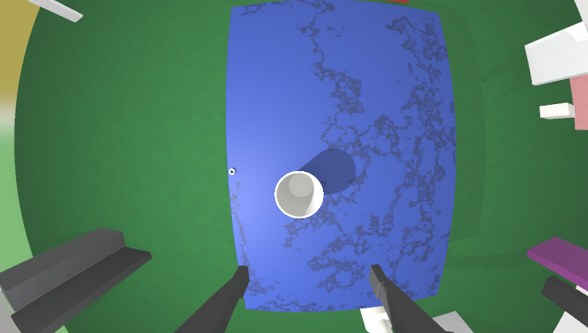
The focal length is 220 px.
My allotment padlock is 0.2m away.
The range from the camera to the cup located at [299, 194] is 0.48m.
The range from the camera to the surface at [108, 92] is 1.22m.
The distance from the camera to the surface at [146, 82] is 1.19m.
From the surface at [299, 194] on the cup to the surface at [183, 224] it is 1.09m.
